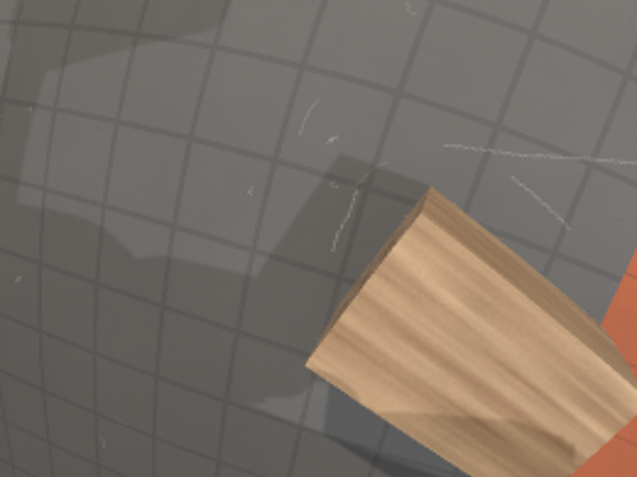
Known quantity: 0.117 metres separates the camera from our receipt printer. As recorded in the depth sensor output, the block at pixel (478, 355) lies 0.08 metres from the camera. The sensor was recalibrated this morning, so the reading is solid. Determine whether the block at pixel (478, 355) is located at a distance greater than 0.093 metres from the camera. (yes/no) No
